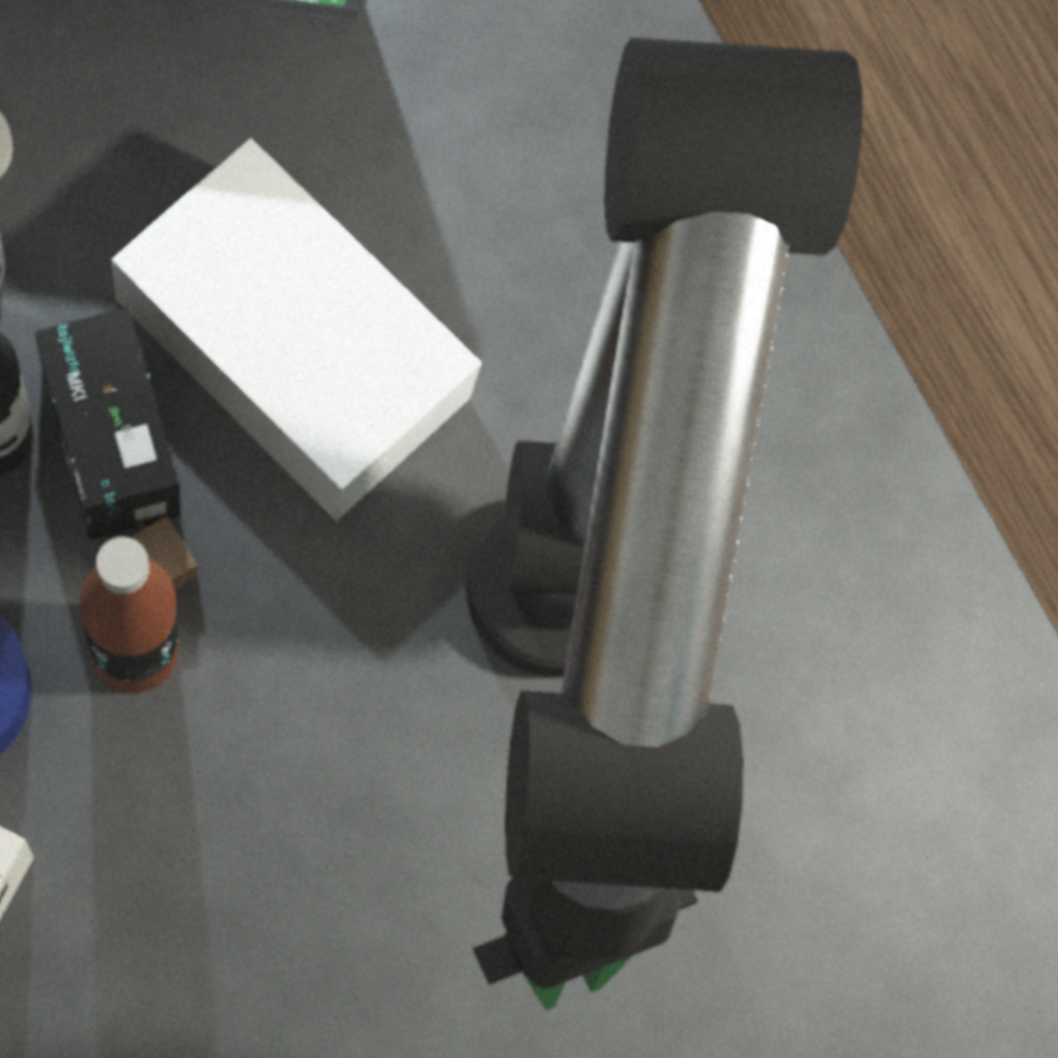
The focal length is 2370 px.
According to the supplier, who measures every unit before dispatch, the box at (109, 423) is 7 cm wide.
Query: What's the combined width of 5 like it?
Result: That would be 35 cm.
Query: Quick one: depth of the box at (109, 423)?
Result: It's 169 cm away.
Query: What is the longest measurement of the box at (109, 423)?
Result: It's 15 cm long.
